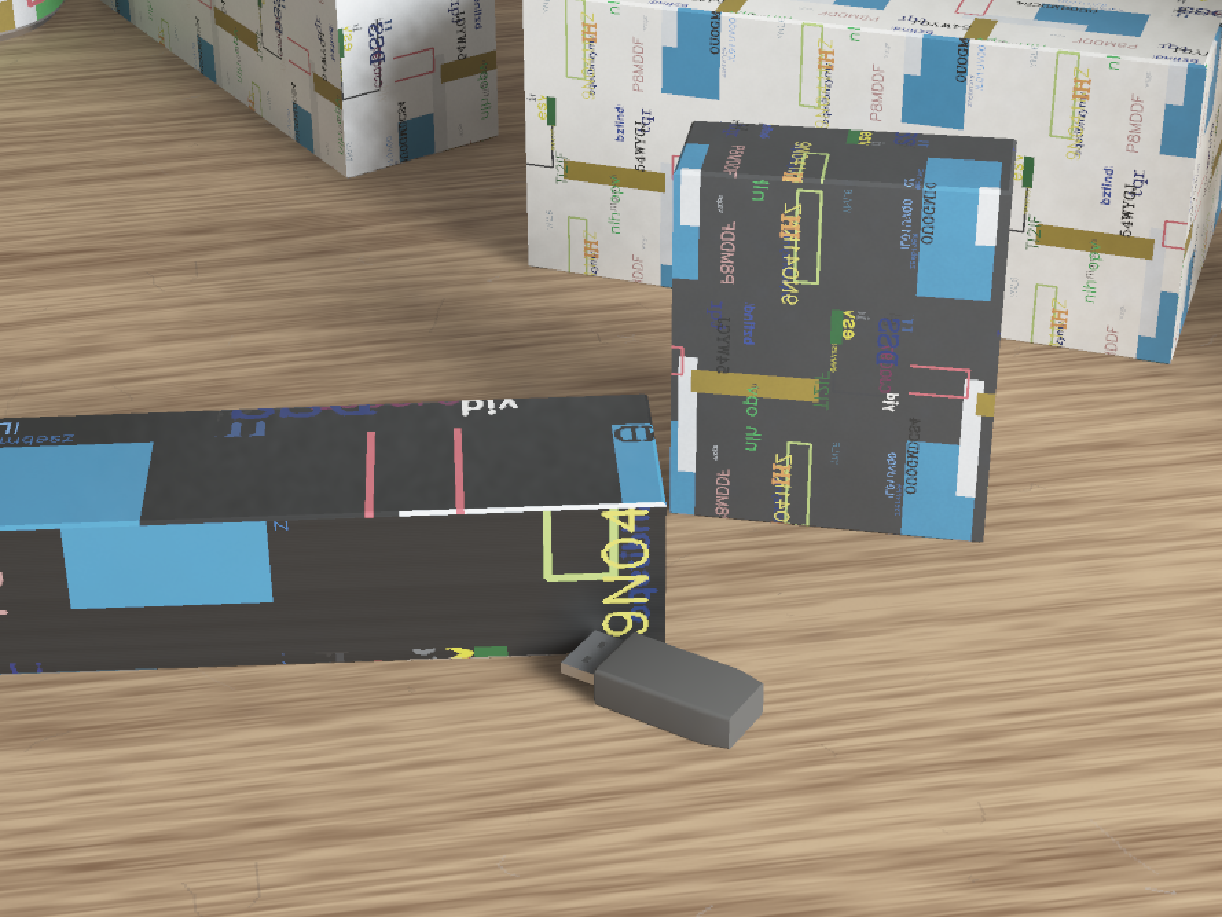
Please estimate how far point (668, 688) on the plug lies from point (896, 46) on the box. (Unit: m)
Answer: 0.2
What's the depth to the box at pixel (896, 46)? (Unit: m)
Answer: 0.628
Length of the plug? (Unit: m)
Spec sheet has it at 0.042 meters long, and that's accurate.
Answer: 0.042
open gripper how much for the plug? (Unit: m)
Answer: 0.018
